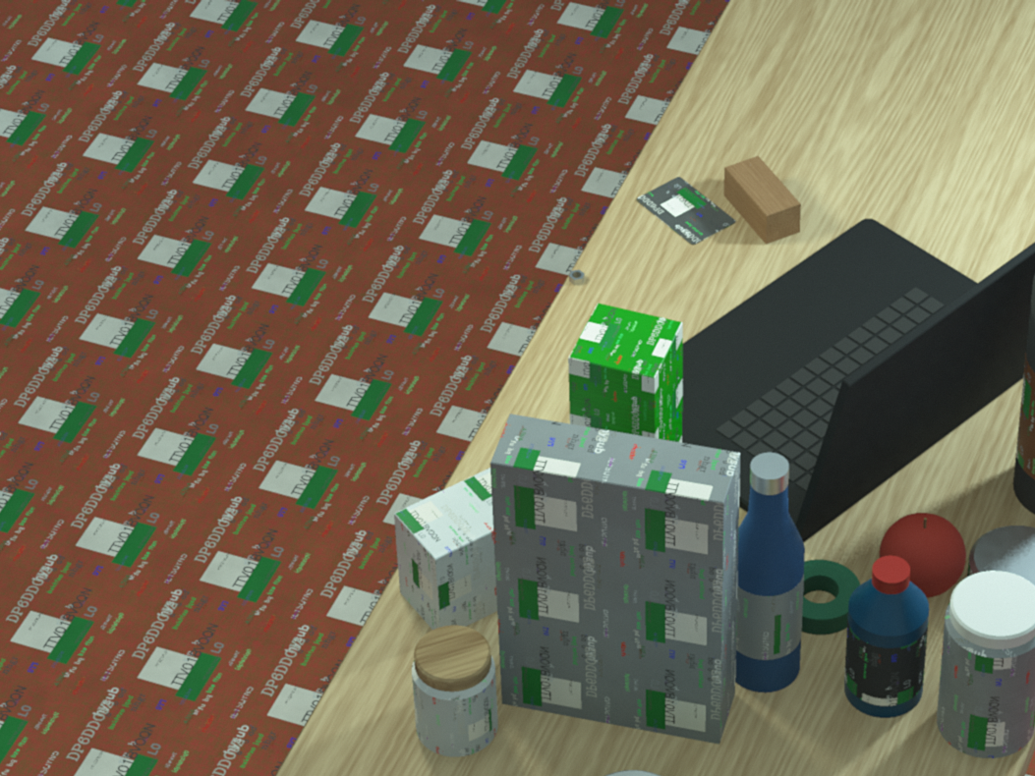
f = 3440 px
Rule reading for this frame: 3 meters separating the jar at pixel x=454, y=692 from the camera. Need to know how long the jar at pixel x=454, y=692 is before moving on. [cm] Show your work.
Distance from the camera = 300.0 cm (given)
Edge pixels: (450, 625), (458, 756)
Size in the image = √((458 - 450)² + (756 - 625)²) = 131 px
True size = distance from the camera × size in the image / focal length = 300.0 × 131 / 3440 = 11.4 cm
